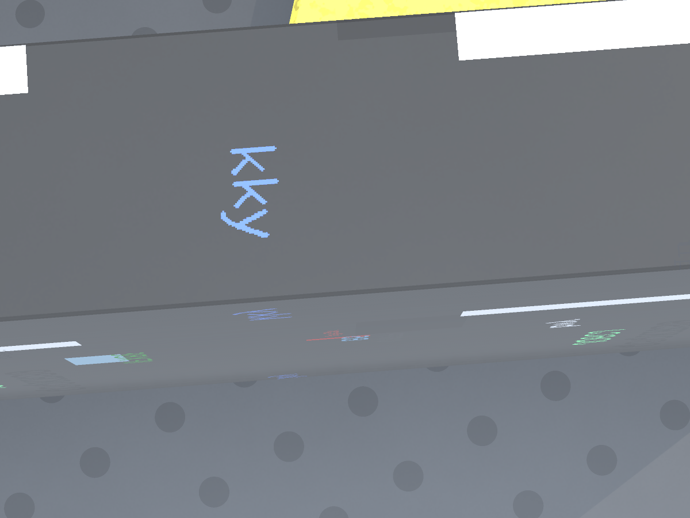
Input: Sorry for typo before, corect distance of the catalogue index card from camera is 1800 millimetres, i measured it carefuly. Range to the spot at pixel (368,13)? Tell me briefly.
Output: Depth: 521 millimetres.
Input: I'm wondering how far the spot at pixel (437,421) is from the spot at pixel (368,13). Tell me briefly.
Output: Looks like 122 millimetres.
